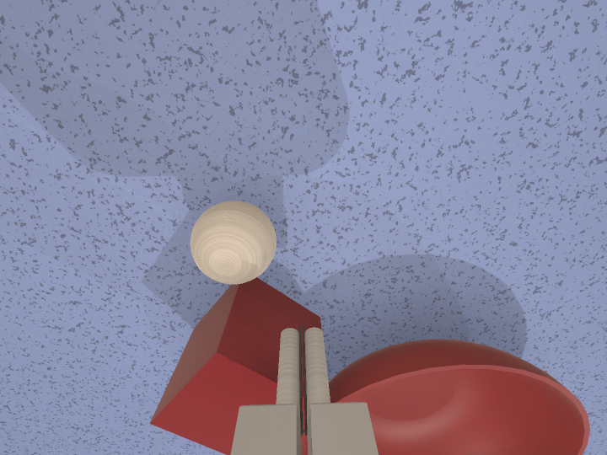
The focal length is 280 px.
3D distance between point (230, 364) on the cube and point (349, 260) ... 0.089 m
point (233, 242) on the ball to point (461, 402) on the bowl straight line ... 0.233 m
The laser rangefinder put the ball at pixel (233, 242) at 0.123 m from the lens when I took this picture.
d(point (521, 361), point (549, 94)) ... 0.14 m
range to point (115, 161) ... 0.147 m
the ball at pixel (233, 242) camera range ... 0.123 m
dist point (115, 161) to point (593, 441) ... 0.456 m
